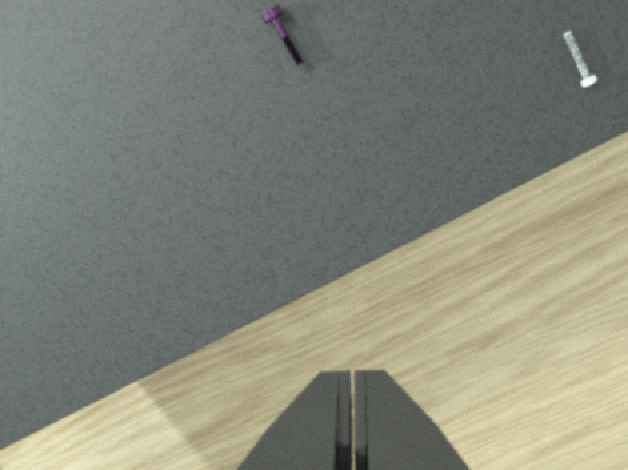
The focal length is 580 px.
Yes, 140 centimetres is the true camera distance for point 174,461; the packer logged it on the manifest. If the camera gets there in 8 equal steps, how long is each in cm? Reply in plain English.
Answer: That would be 17.5 centimetres.
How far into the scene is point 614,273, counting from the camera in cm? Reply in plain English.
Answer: The camera is separated from point 614,273 by 117.6 centimetres.
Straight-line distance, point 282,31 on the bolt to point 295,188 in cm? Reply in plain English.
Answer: A string stretched from point 282,31 on the bolt to point 295,188 would measure 10.6 centimetres.
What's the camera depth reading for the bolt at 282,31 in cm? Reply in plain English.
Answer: The range from the camera to the bolt at 282,31 is 38.2 centimetres.
